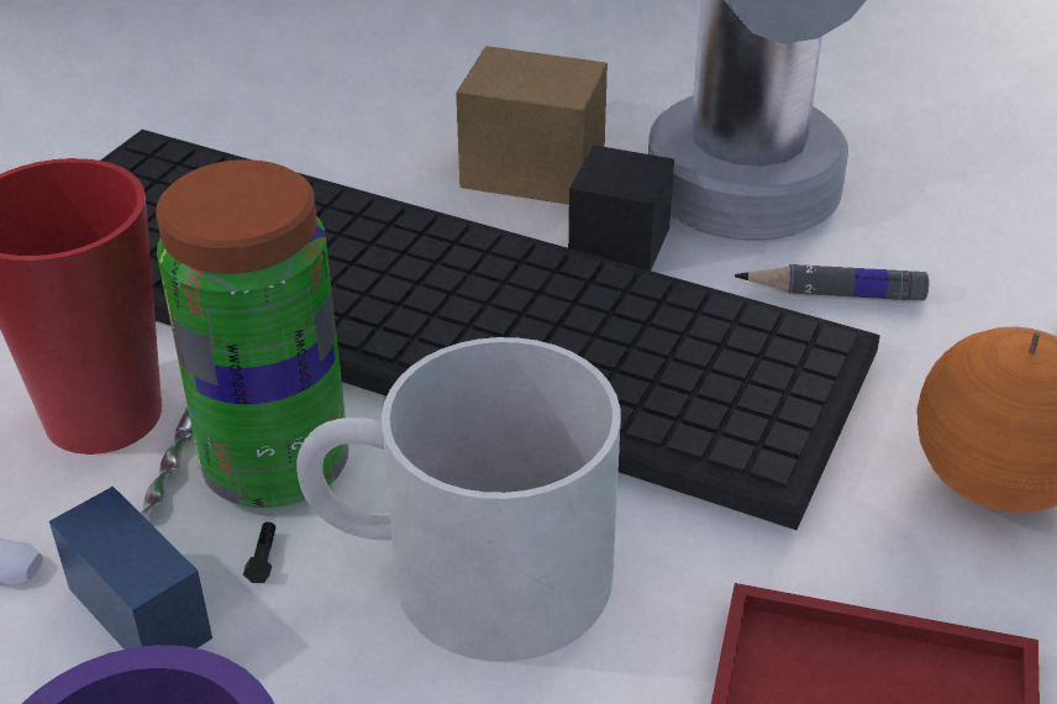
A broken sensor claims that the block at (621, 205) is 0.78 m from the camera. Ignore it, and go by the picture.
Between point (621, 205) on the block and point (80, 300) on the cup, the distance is 0.271 m.
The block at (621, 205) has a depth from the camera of 0.727 m.
